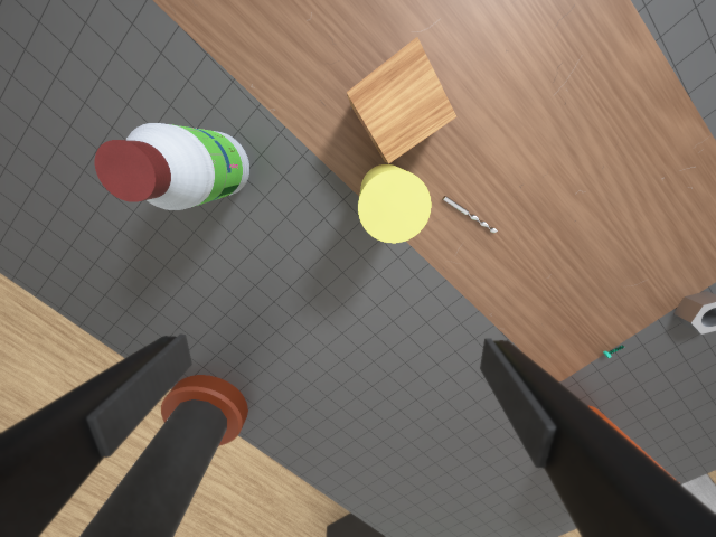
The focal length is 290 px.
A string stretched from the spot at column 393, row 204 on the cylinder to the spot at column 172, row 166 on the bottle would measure 4.9 inches.
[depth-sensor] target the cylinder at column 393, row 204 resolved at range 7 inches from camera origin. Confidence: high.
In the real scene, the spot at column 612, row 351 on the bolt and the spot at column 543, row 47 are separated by 12 inches, point to point.
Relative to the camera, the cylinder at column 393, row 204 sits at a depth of 7 inches.
